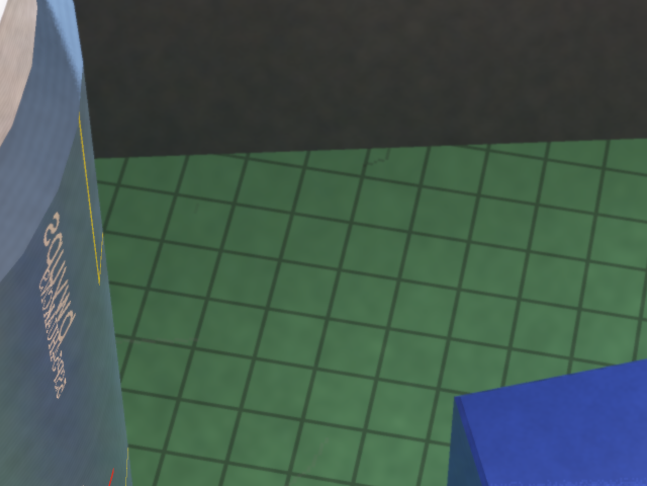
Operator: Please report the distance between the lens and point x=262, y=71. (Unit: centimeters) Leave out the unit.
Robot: 34.3
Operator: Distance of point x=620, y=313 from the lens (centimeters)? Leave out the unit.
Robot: 34
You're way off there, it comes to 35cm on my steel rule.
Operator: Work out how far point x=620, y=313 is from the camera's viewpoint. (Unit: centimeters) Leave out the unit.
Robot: 35
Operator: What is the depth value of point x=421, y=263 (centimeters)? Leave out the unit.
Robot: 35.5
